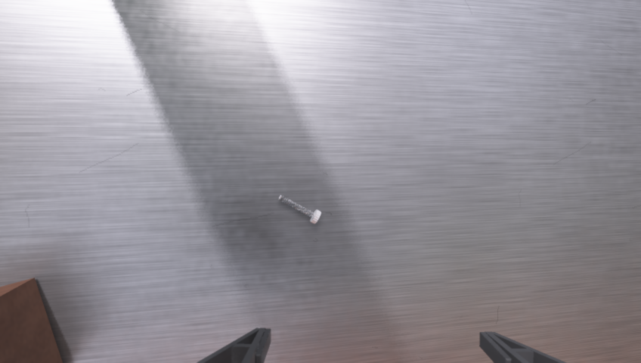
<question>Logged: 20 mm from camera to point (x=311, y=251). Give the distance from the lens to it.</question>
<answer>About 20cm, going by the photo. Is 20 mm a typo?</answer>
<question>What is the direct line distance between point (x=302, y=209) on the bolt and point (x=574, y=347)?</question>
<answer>20cm</answer>
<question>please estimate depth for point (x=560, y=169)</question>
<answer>23cm</answer>
